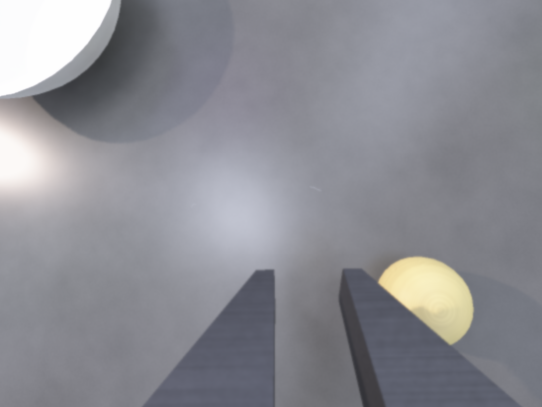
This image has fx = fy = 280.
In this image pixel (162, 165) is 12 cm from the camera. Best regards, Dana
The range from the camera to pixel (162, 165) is 12 cm.
